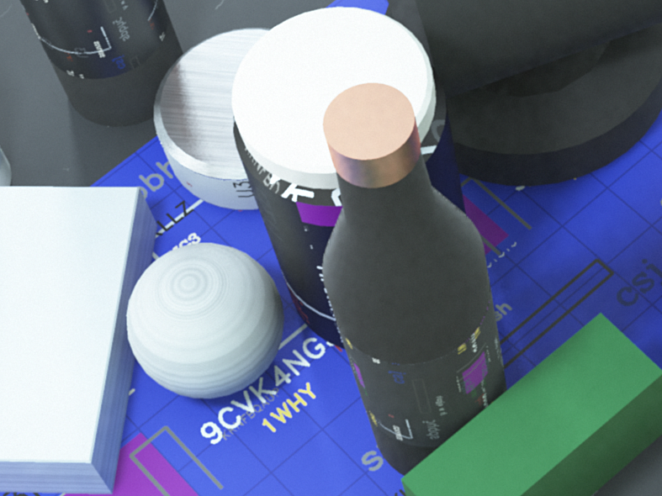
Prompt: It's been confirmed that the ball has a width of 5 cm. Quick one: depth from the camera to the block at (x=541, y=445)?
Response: approx. 54.4 cm

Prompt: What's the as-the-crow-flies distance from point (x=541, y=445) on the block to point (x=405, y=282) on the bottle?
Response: approx. 8.7 cm

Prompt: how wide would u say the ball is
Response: 5 cm

